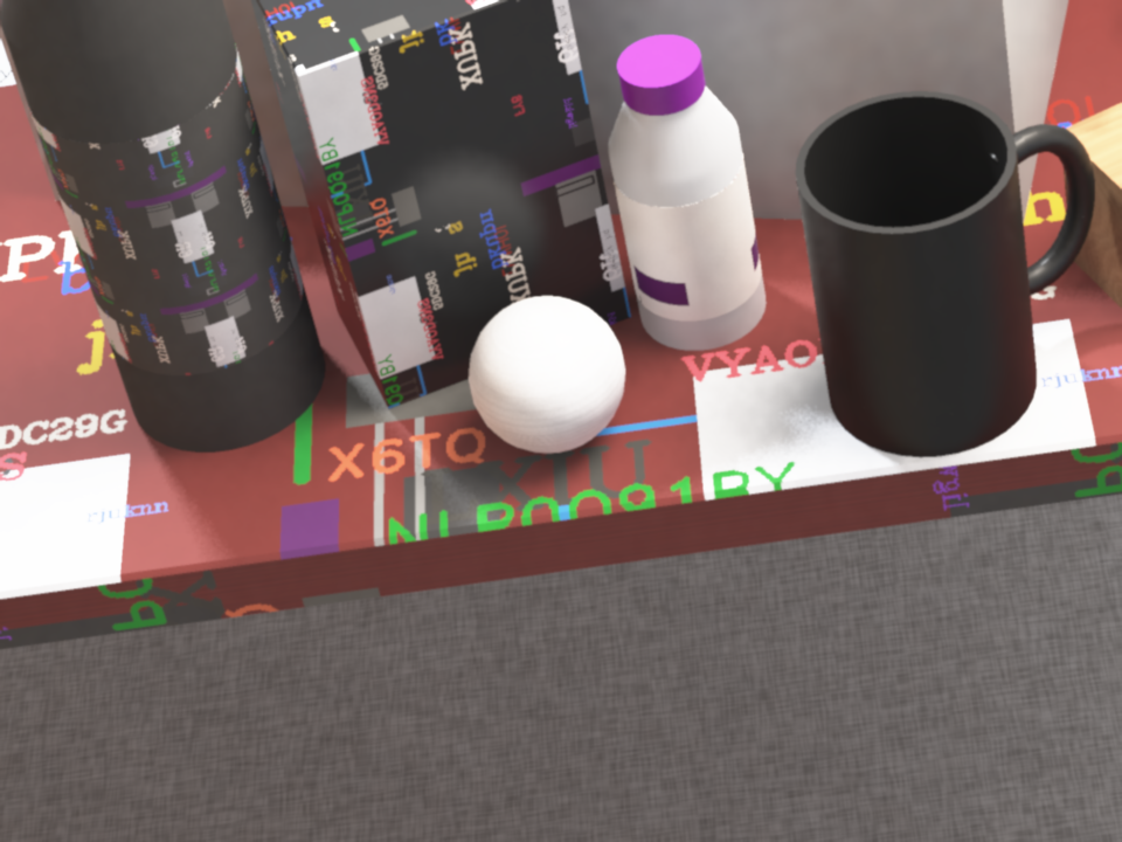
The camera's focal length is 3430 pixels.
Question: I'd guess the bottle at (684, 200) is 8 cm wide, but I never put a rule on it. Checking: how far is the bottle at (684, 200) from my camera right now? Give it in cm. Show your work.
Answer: Actual span ~ 4.7 cm
Edge pixels: (619, 204), (746, 180)
Span in pixels = sqrt((746 - 619)**2 + (204 - 180)**2) = 129 px
Distance = focal length * actual span / span in pixels = 3430 * 4.7 / 129 = 125.0 cm
